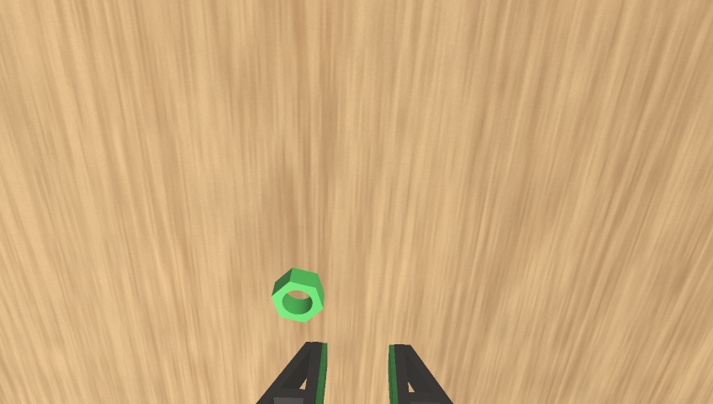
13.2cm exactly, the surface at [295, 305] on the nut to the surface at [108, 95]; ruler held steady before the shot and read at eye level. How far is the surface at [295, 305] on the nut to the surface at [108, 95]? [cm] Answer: It's 13.2cm.
